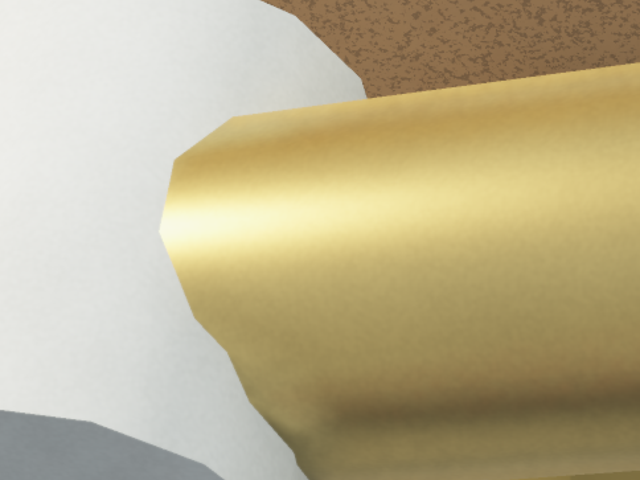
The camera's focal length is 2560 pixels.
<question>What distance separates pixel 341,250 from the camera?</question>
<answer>It's roughly 28.1cm from the lens.</answer>
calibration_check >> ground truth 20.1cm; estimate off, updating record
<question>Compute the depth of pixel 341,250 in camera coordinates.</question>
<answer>The camera is 20.1cm from pixel 341,250.</answer>
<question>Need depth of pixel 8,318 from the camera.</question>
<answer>The depth is 20.2cm.</answer>
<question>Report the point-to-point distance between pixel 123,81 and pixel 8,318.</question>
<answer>I get 2.6cm.</answer>
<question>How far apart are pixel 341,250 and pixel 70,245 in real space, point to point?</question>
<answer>It comes to 2.2cm.</answer>
